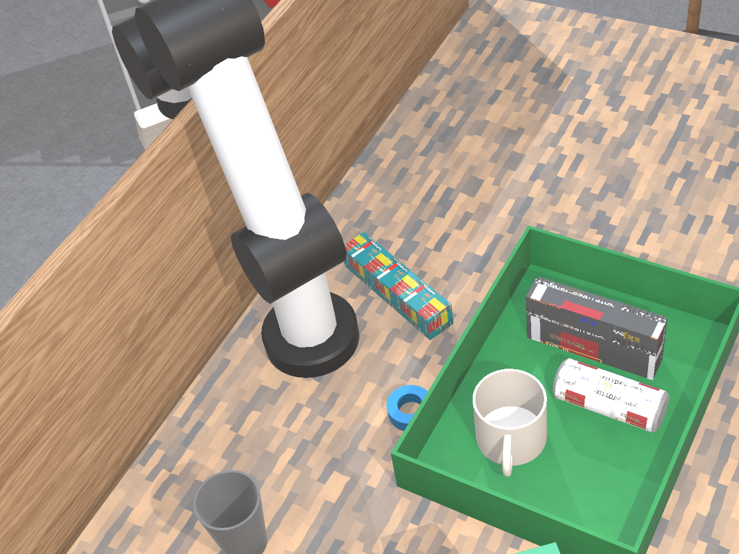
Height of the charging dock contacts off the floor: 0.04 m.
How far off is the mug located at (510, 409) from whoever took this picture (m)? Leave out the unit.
1.42

